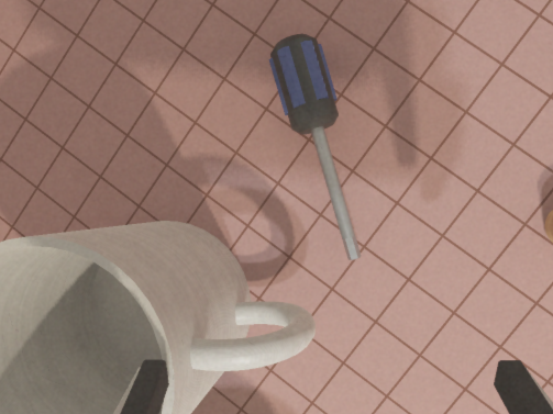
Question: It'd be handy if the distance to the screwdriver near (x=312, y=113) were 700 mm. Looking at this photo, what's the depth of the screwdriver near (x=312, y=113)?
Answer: 200 mm.

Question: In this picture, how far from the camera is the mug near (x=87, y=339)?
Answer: 231 mm.

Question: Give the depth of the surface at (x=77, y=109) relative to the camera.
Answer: 244 mm.

